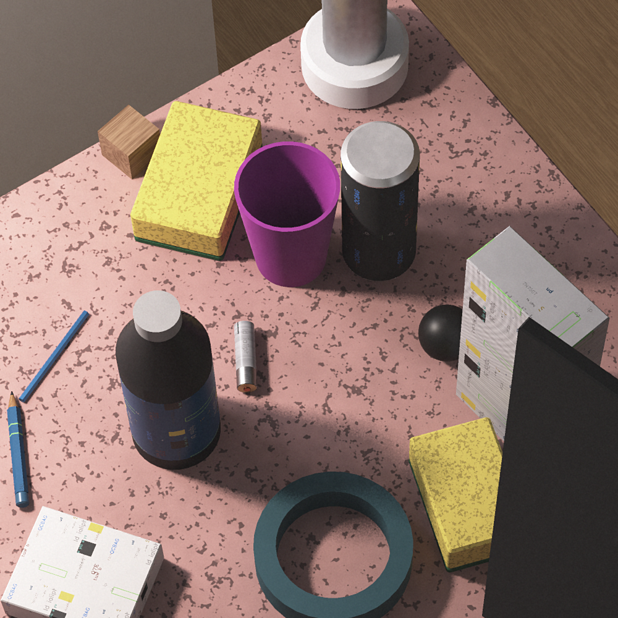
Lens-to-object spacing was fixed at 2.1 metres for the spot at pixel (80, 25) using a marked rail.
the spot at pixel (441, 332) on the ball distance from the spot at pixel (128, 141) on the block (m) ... 0.3
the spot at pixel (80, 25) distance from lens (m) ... 2.1
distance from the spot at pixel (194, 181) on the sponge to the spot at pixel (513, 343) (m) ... 0.3
